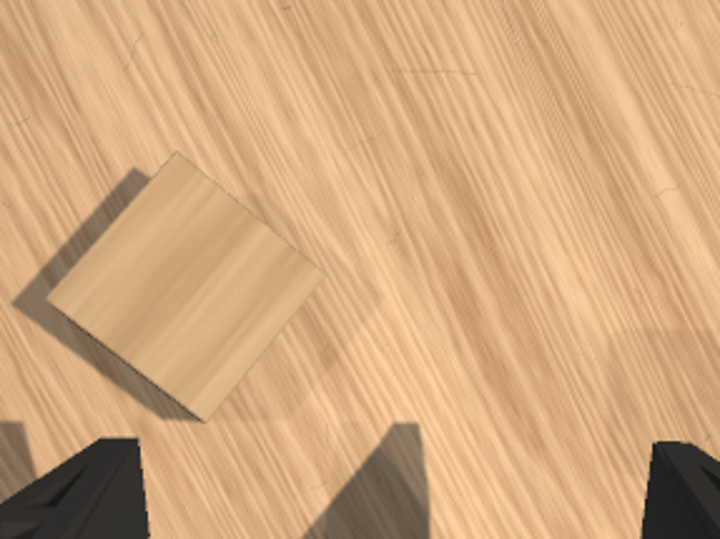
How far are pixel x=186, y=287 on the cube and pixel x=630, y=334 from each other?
131 millimetres
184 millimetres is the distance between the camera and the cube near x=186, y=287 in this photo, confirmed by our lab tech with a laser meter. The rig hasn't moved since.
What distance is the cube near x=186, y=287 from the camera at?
184 millimetres
